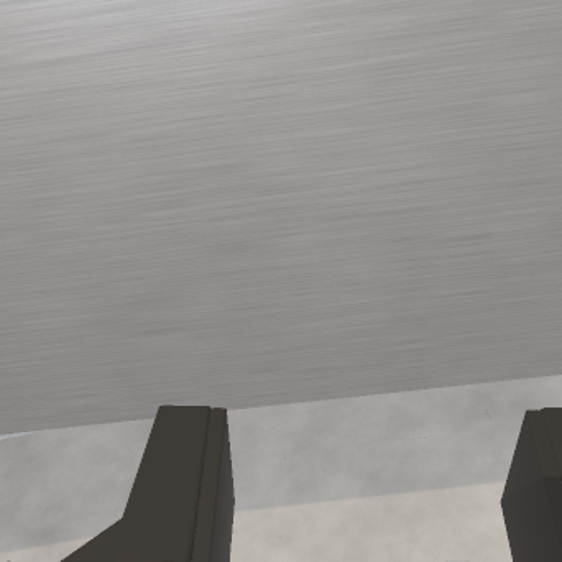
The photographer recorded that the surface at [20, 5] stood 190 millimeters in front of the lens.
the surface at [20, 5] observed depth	190 millimeters
